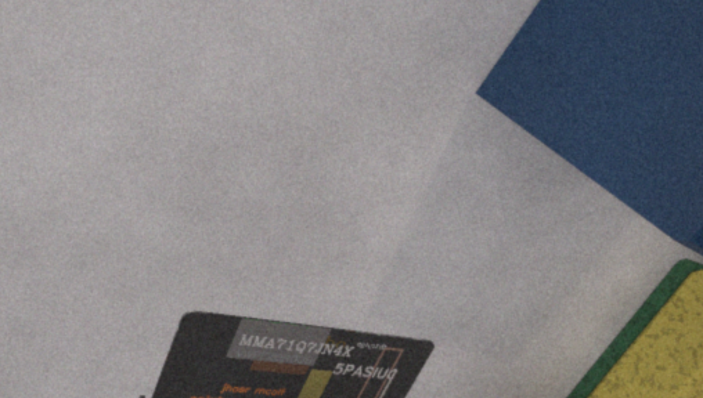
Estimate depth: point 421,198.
19.4 centimeters
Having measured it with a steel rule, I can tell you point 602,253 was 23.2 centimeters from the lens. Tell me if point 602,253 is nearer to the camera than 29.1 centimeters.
yep
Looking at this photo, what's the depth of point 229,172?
16.8 centimeters
